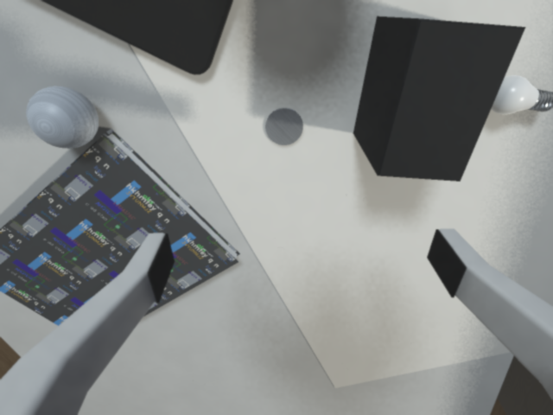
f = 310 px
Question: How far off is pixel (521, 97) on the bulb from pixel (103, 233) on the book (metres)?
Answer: Straight-line distance, pixel (103, 233) on the book to pixel (521, 97) on the bulb: 0.297 meters.

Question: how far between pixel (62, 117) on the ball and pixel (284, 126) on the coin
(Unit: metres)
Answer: Straight-line distance, pixel (62, 117) on the ball to pixel (284, 126) on the coin: 0.131 meters.

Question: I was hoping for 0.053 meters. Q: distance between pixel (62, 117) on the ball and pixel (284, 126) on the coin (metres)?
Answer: The Euclidean distance from pixel (62, 117) on the ball to pixel (284, 126) on the coin measures 0.131 meters.

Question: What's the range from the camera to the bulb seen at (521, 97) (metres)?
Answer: The depth of the bulb seen at (521, 97) is 0.177 meters.

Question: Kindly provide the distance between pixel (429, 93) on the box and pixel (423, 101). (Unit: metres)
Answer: A straight line from pixel (429, 93) on the box to pixel (423, 101) would be 0.004 meters long.

